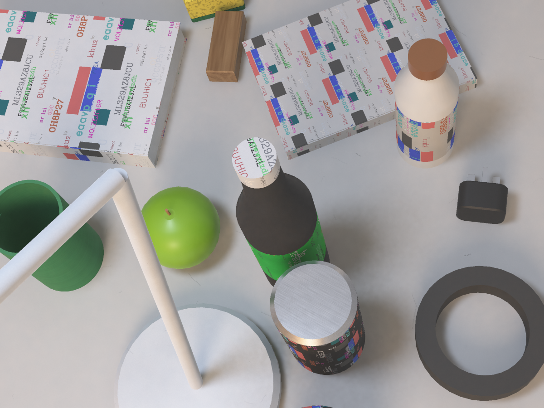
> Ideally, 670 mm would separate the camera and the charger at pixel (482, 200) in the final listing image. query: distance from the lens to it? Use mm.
753
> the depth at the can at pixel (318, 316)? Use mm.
647
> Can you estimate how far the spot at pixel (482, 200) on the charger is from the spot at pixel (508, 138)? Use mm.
87
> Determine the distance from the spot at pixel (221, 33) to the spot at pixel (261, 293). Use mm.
266
